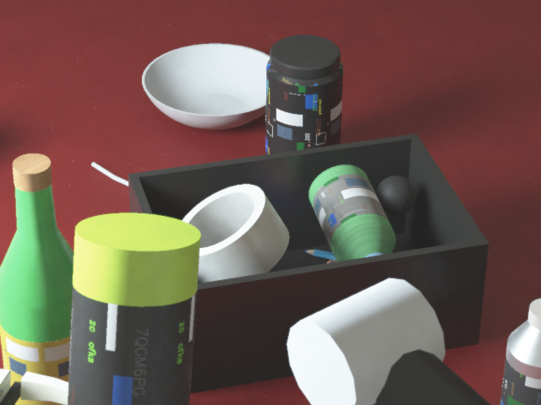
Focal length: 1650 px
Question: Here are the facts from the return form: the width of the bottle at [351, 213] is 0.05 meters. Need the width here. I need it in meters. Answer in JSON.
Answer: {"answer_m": 0.05}

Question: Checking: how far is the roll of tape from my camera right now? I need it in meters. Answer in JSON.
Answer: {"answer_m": 1.24}

